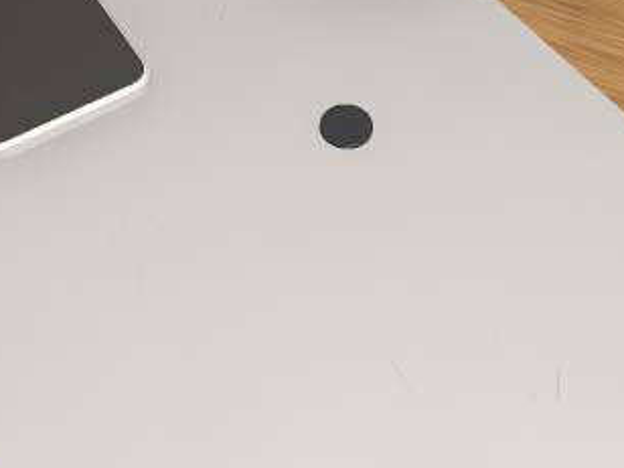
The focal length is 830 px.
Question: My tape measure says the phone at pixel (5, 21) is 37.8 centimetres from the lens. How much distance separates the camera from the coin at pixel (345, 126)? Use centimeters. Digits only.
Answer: 36.8

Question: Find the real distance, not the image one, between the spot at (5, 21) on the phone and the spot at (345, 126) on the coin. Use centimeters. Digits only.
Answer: 16.5

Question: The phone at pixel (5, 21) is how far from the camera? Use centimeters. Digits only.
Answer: 37.8

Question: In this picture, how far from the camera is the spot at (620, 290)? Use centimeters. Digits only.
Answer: 33.8

